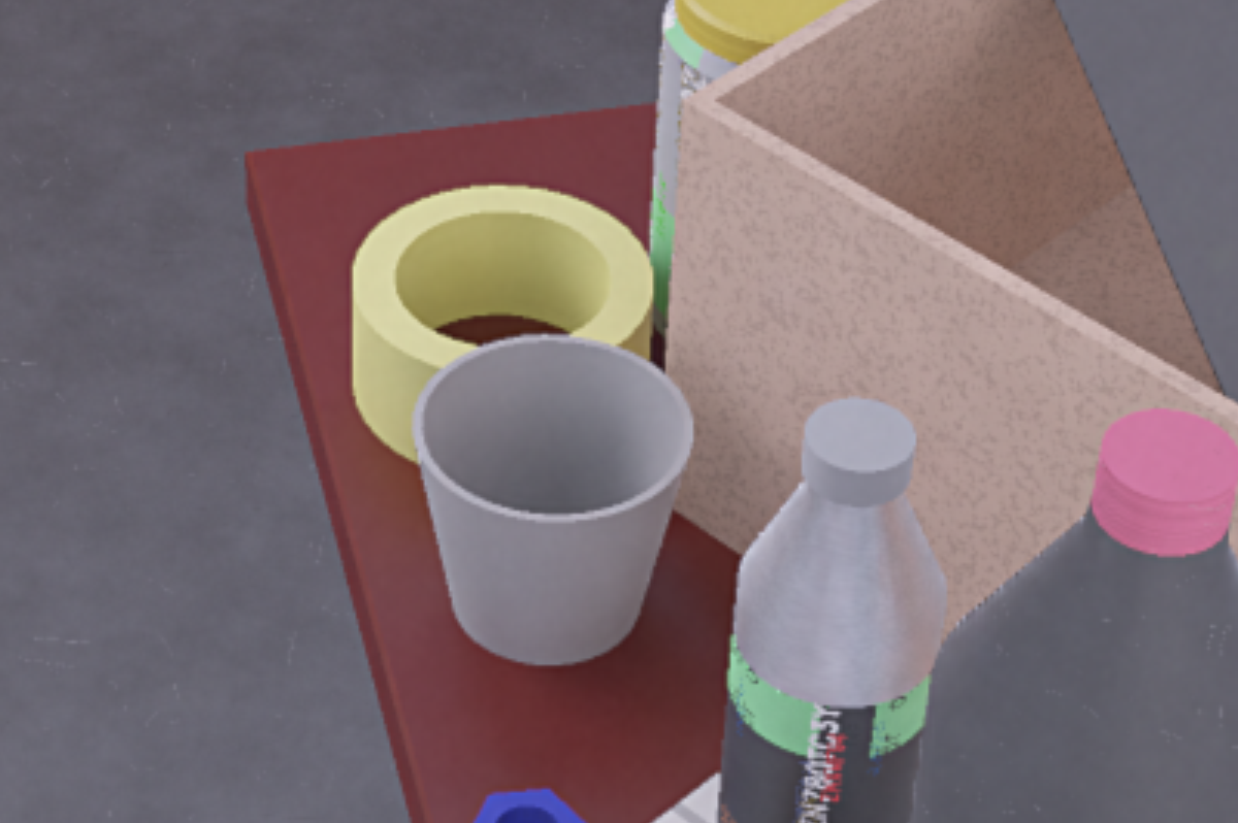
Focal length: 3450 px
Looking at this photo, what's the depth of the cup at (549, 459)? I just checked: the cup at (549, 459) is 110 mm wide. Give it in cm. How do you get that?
Actual span = 11.0 cm (your figure)
Edges: (419, 457), (664, 534)
Apparent span = sqrt((664 - 419)^2 + (534 - 457)^2) = 257 px
Distance from the camera = focal length * actual span / apparent span = 3450 * 11.0 / 257 = 147.7 cm
